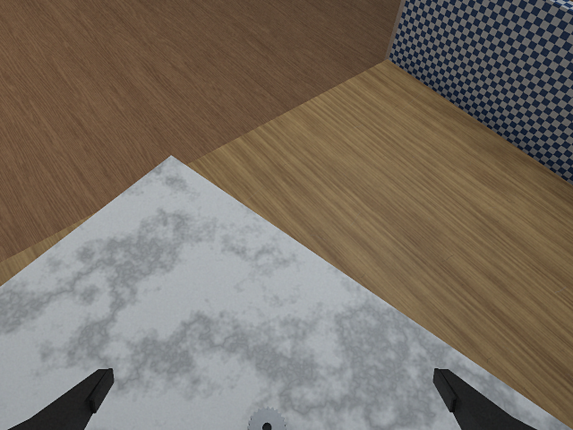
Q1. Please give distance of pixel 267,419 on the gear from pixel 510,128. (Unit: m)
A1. Roughly 0.51 metres in a straight line.

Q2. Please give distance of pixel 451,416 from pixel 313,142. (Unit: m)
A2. About 0.36 metres apart.

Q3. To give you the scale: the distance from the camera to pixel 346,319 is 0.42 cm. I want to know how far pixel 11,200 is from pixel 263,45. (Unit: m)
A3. I get 1.12 metres.

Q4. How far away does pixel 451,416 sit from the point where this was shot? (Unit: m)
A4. It's about 0.37 metres away.

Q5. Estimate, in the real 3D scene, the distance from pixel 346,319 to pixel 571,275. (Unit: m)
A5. Roughly 0.27 metres in a straight line.

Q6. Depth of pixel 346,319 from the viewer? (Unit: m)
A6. 0.42 cm can't be right. It looks like about 0.42 metres.

